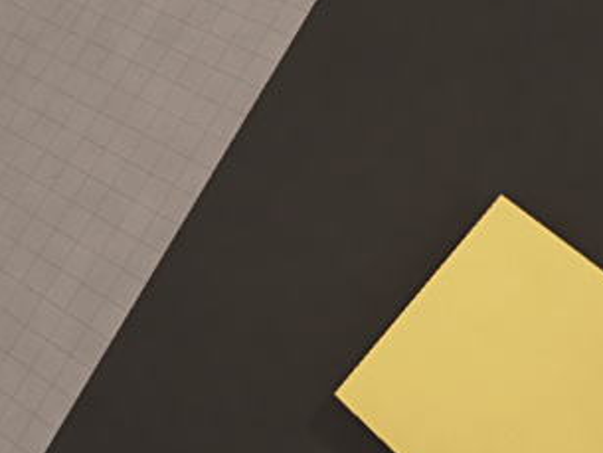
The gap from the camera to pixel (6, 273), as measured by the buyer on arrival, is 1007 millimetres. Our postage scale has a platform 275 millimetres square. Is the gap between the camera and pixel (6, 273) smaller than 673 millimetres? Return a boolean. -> False
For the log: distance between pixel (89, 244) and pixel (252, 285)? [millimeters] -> About 826 millimetres
